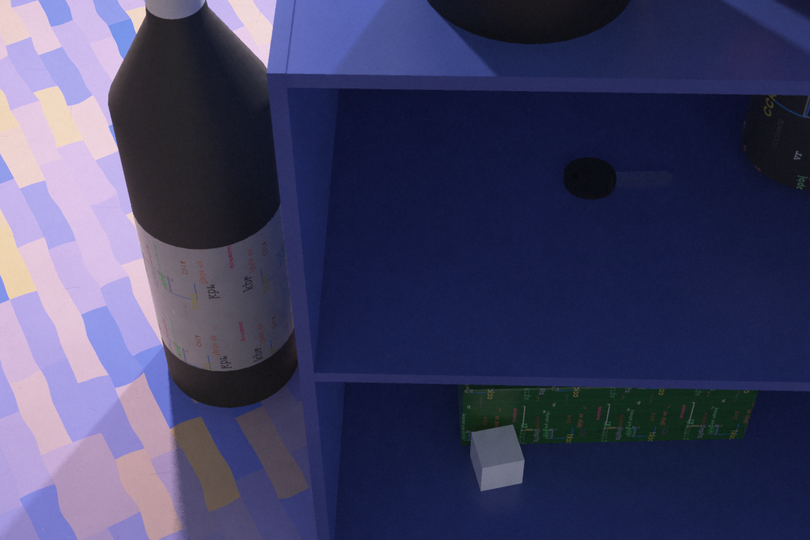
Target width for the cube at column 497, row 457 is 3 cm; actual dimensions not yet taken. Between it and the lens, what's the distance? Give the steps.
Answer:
Actual size ≈ 3.1 cm
Edges: (472, 462), (521, 452)
Apparent size = sqrt((521 - 472)^2 + (462 - 452)^2) = 50 px
Focal length ≈ 1400 px
Distance from the camera = focal length * actual size / apparent size = 1400 * 3.1 / 50 = 86.8 cm
